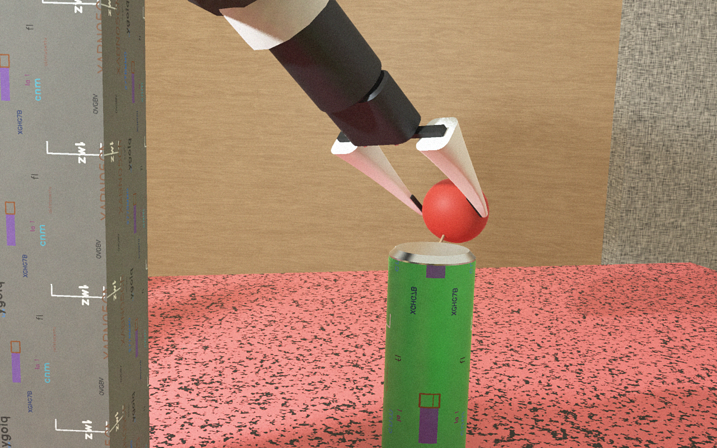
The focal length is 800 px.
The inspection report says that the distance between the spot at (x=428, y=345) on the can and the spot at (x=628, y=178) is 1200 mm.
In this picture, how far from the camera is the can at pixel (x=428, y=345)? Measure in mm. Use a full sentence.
The camera depth at the can at pixel (x=428, y=345) is 468 mm.
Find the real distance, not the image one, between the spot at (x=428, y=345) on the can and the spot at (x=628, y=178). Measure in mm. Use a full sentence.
The direct distance between the spot at (x=428, y=345) on the can and the spot at (x=628, y=178) works out to 1200 mm.
